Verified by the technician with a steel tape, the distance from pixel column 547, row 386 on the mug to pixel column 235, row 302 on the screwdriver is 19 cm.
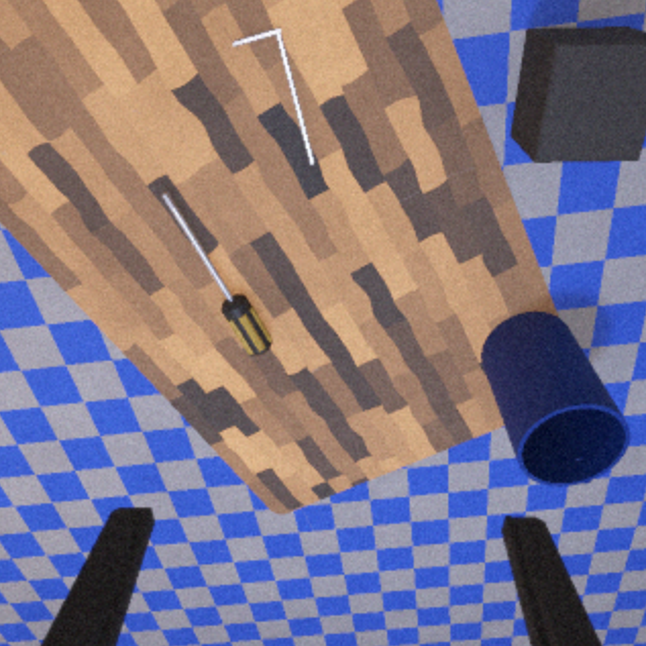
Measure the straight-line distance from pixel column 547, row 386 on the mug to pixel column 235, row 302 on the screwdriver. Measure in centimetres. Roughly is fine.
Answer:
19
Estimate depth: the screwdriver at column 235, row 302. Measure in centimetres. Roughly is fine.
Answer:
38
